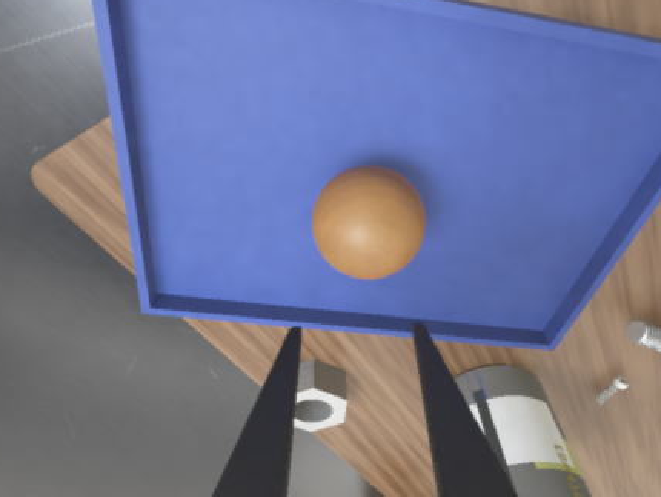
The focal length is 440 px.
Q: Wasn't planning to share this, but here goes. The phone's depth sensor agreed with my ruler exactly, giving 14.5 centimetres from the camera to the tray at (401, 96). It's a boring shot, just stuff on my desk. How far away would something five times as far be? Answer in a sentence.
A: Going by the figure you gave, it's 72.5 centimetres.
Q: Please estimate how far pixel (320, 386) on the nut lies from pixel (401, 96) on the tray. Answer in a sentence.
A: From pixel (320, 386) on the nut to pixel (401, 96) on the tray it is 14.5 centimetres.
